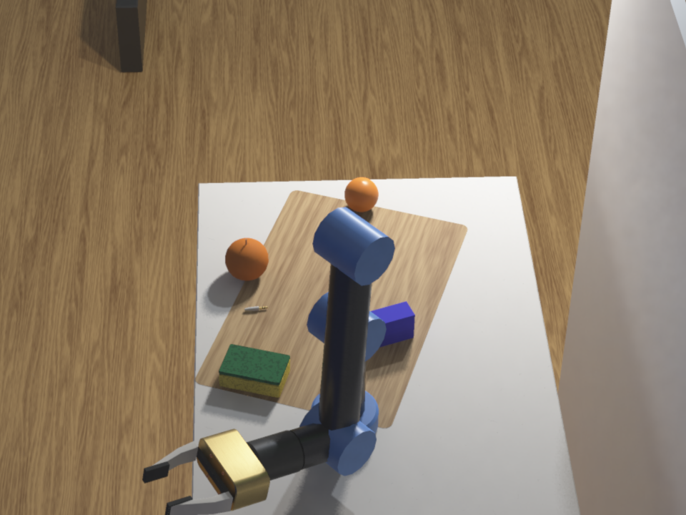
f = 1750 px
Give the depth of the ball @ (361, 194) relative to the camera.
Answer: 2.85m from the camera.
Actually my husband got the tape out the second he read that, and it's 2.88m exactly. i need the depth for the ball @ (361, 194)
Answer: No need to estimate: it's 2.88m.
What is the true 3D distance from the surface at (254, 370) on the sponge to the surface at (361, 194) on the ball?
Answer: 0.42m
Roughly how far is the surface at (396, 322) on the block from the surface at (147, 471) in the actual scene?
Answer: I get 0.52m.
